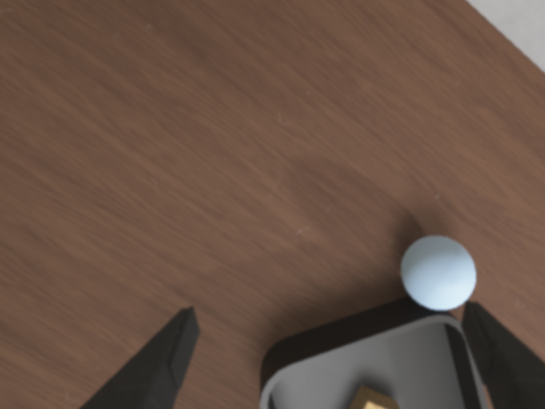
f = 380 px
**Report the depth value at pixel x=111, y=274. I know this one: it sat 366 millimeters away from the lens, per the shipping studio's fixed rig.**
366 millimeters

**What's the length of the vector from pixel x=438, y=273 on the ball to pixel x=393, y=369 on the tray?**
131 millimeters

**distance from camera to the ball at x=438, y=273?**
310 millimeters

